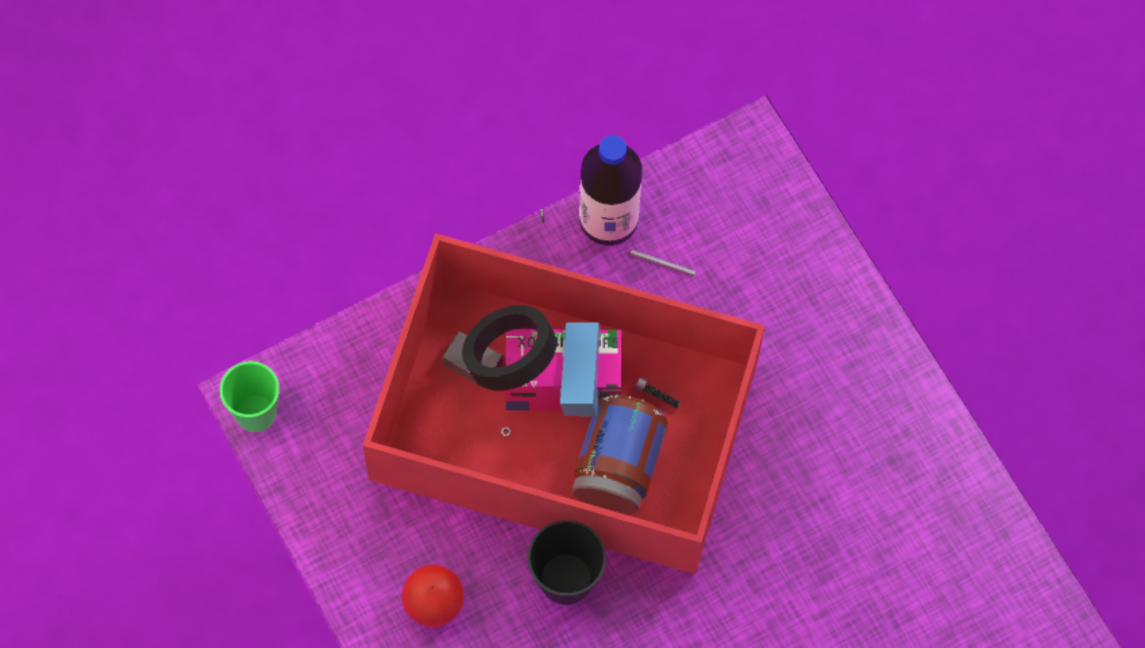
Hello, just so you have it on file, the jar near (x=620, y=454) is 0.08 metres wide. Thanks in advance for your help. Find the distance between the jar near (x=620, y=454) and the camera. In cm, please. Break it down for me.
True size ~ 8.0 cm, as given
Edges: (583, 442), (655, 464)
Size in pixels = sqrt((655 - 583)**2 + (464 - 442)**2) = 75 px
Focal length ~ 2940 px
Distance = focal length * true size / size in pixels = 2940 * 8.0 / 75 = 313.6 cm
